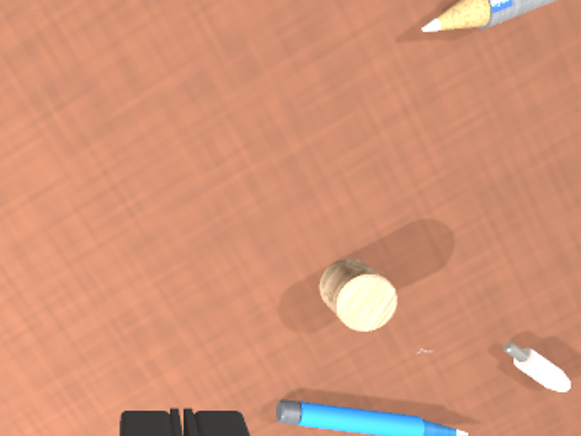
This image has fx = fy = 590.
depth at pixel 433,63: 11.2 in
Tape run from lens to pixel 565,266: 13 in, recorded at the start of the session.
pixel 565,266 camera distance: 13 in
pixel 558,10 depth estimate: 11.8 in
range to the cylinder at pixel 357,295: 10.9 in
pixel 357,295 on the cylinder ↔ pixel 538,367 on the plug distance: 4.2 in
